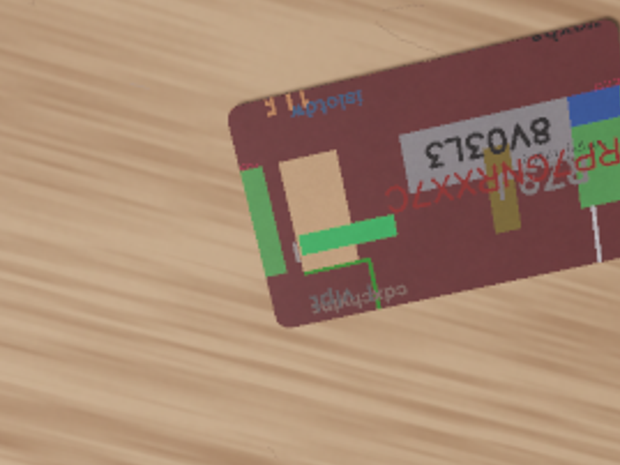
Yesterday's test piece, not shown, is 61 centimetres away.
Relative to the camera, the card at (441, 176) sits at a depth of 20 centimetres.
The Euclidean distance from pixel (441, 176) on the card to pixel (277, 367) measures 6 centimetres.
